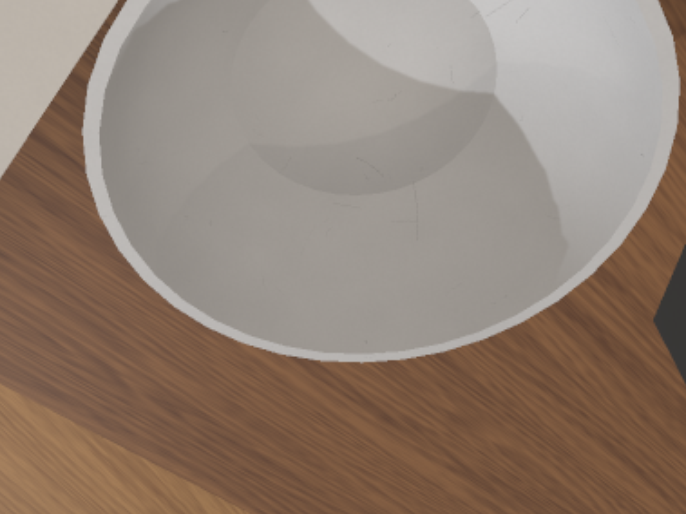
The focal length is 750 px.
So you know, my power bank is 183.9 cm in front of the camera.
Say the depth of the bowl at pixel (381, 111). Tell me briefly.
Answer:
It's 17.2 cm away.
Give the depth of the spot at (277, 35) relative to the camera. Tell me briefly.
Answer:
It's 15.8 cm away.
